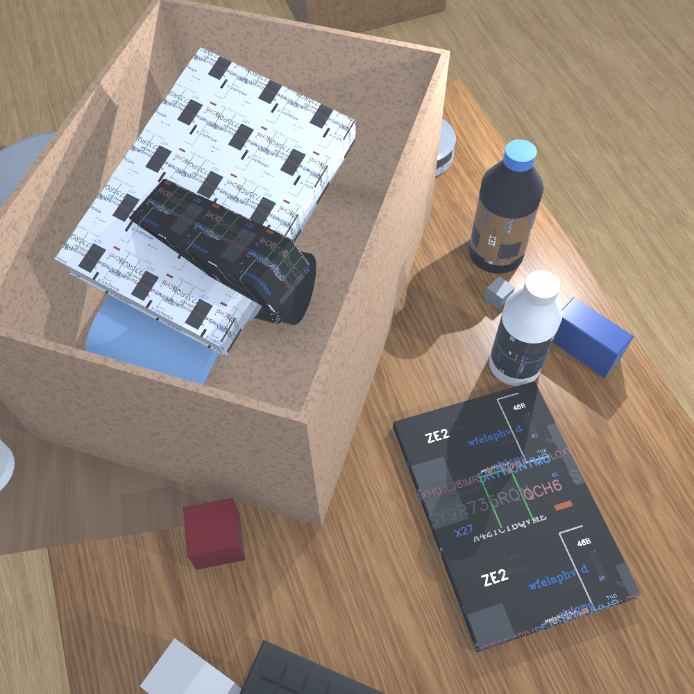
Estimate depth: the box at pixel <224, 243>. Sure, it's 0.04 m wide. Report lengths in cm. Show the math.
Actual span = 4.0 cm, as given
Edge pixels: (203, 271), (236, 213)
Span in the image = √((236 − 203)² + (271 − 213)²) = 67 px
Focal length ≈ 750 px
Depth = focal length × actual span / span in the image = 750 × 4.0 / 67 = 44.8 cm
